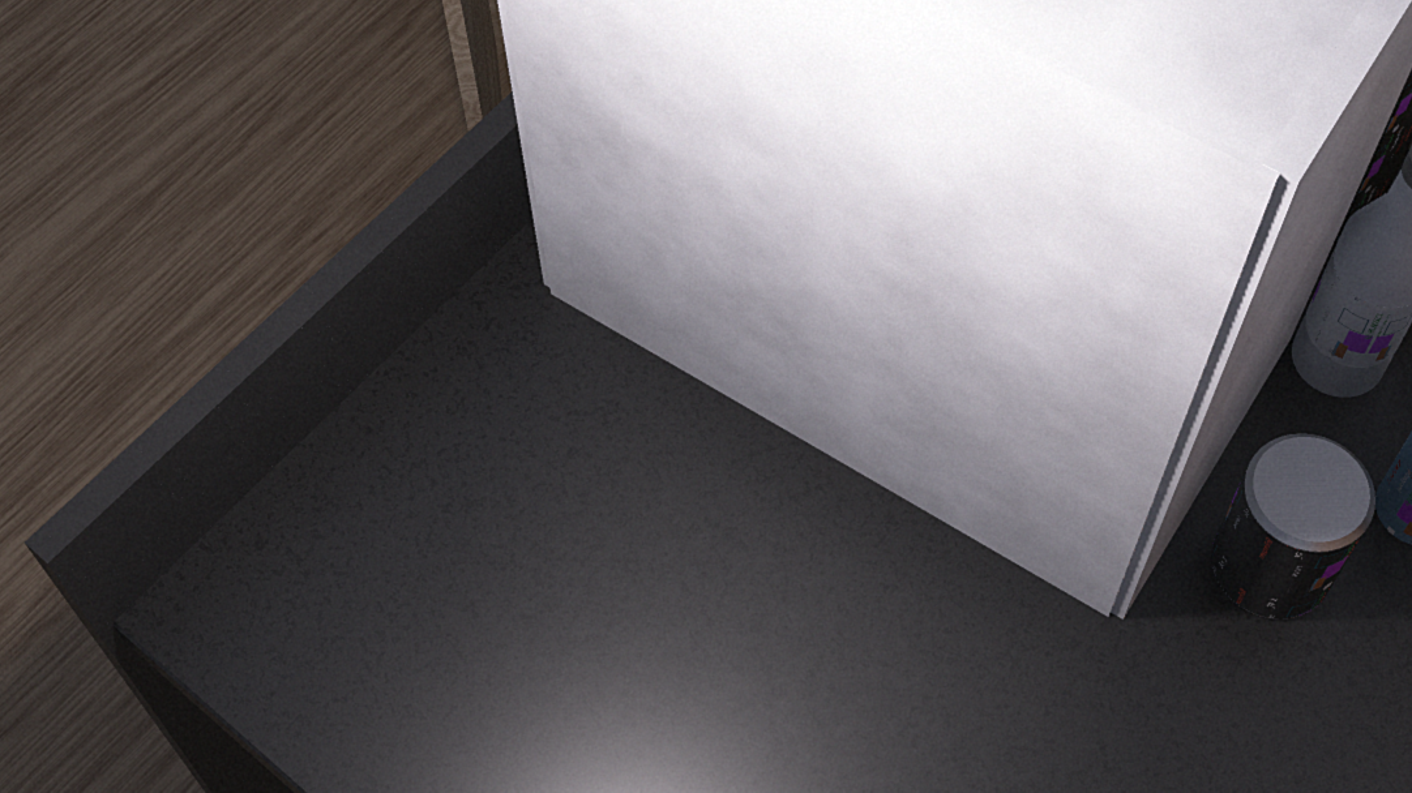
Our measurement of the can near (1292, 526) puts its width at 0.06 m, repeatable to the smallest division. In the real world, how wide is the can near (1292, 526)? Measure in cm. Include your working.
Real span ~ 6.0 cm (given)
Answer: 6.0 cm
